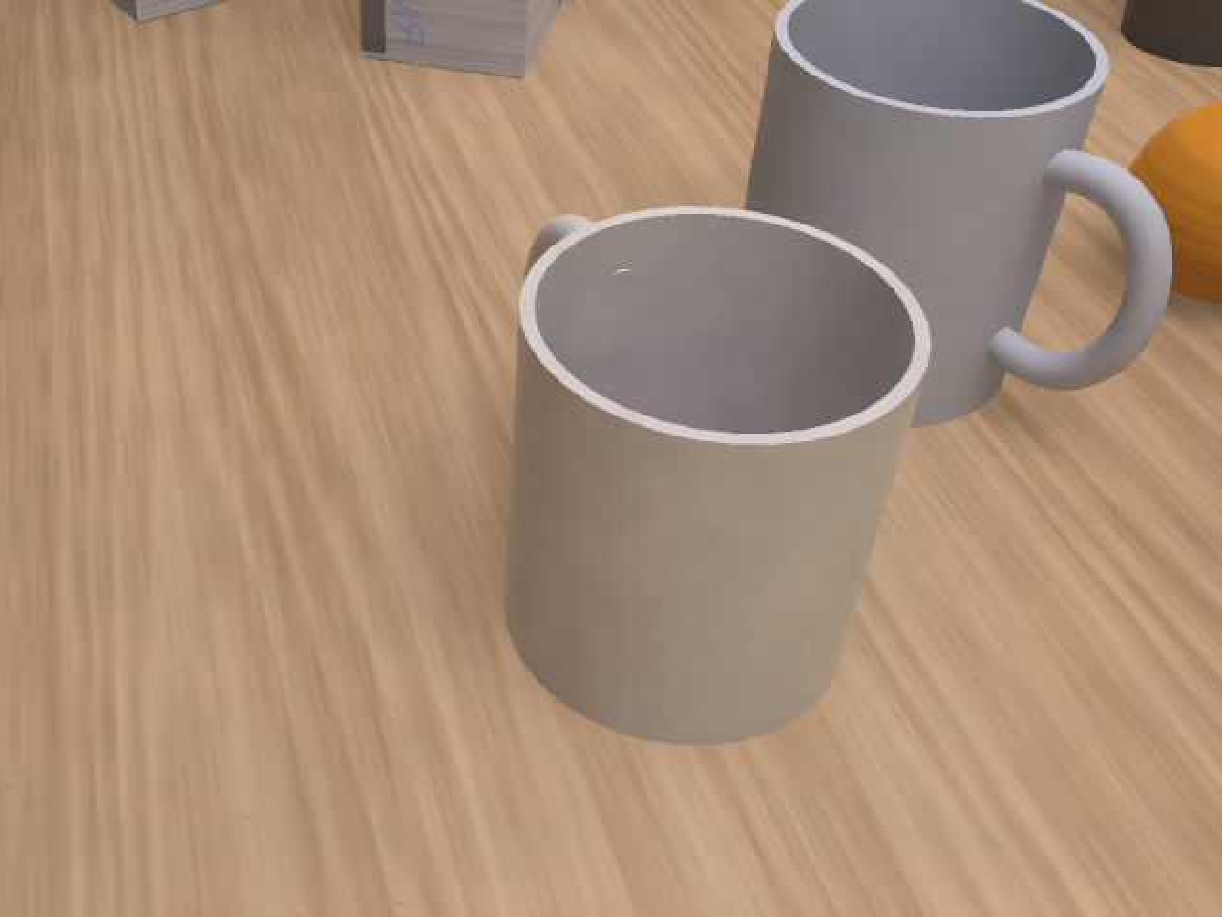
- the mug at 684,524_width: 7.5 centimeters.
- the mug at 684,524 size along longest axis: 11.7 centimeters.
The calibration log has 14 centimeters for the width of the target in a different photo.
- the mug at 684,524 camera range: 26.4 centimeters.
